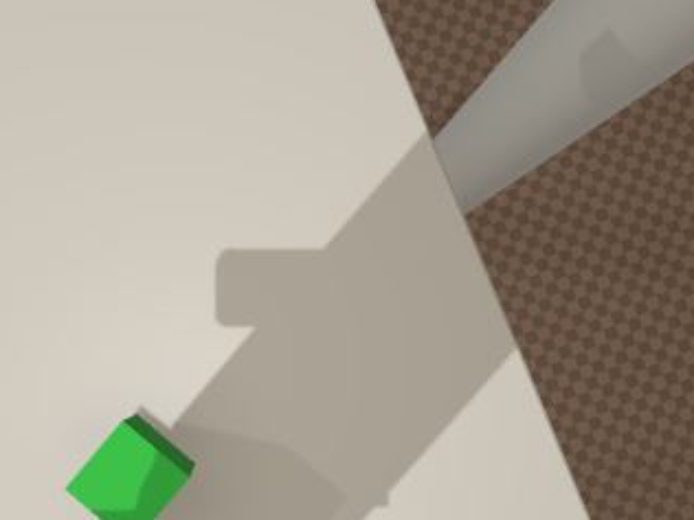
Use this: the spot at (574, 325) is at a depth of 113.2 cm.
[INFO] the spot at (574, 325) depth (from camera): 113.2 cm
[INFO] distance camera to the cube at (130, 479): 20.5 cm
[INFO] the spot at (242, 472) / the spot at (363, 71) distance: 19.2 cm
